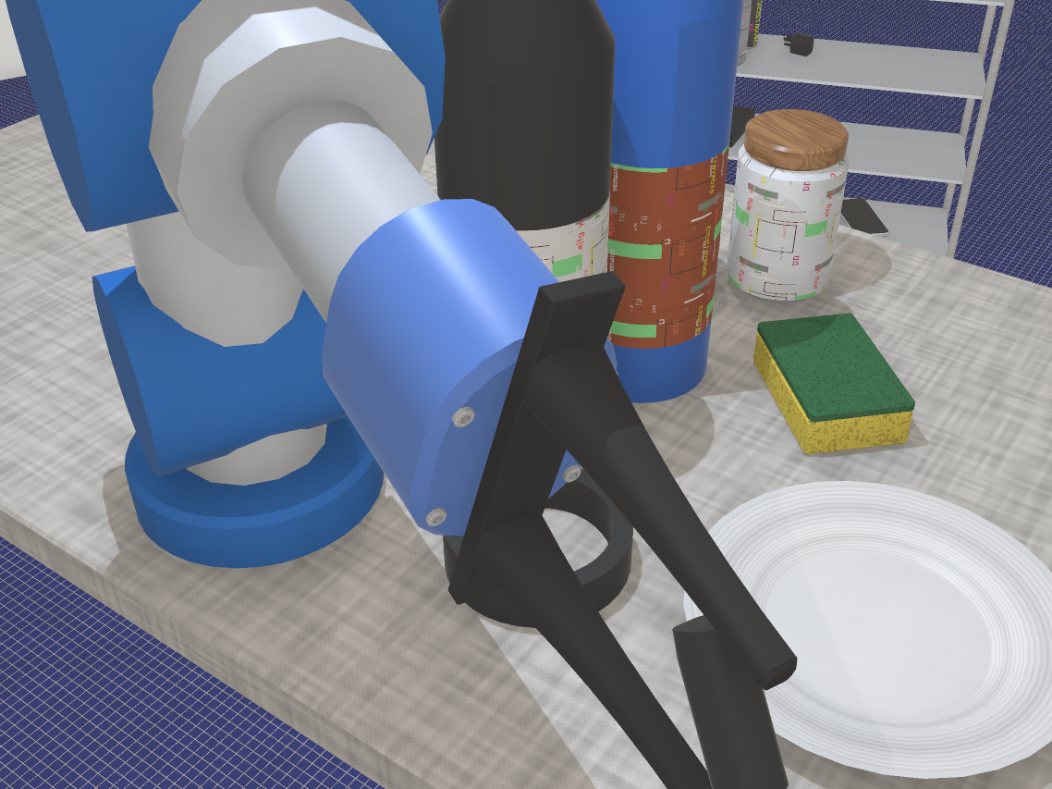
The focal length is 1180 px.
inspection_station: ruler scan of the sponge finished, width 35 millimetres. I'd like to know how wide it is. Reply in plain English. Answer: 35 millimetres wide.
